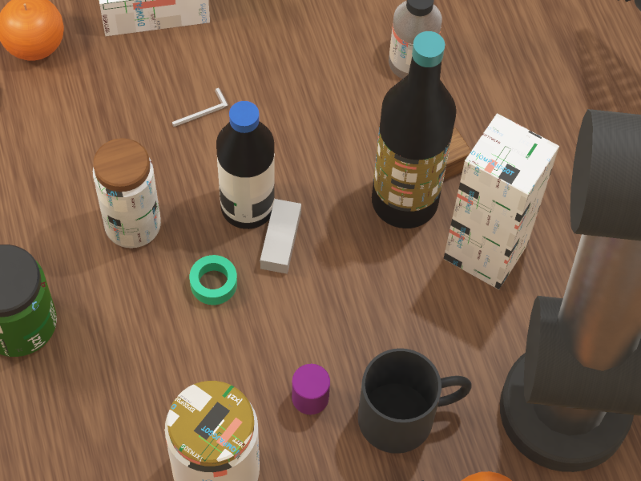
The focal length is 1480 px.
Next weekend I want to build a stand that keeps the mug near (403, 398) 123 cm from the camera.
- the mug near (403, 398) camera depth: 156 cm
